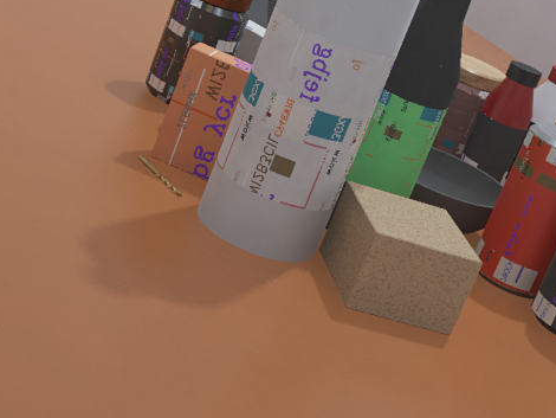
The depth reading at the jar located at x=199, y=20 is 46.4in.
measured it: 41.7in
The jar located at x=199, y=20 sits 41.7in from the camera.
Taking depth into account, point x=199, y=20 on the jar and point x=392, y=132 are 8.1in apart.
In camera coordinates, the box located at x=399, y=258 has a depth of 33.1in.
